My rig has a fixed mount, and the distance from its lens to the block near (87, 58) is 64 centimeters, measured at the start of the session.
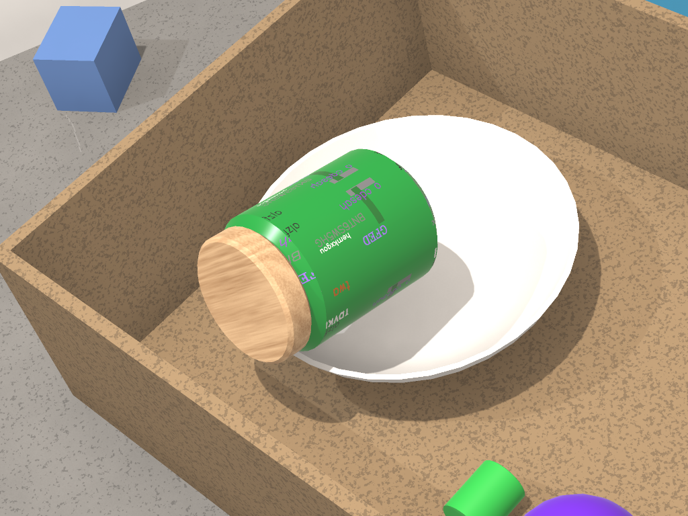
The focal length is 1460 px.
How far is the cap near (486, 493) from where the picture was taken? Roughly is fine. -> 48 centimeters.
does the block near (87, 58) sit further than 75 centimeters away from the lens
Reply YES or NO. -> NO.
